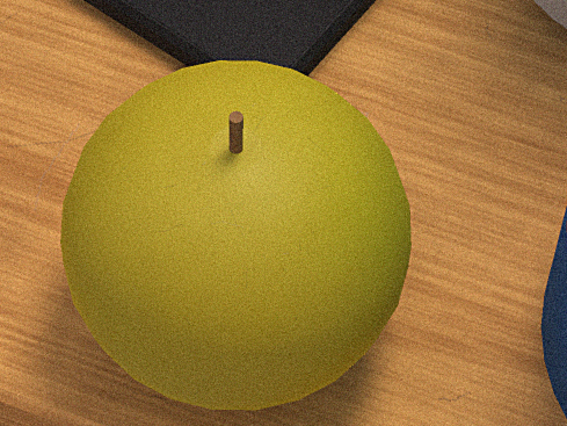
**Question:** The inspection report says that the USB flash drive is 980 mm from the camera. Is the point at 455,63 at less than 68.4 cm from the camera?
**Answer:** yes

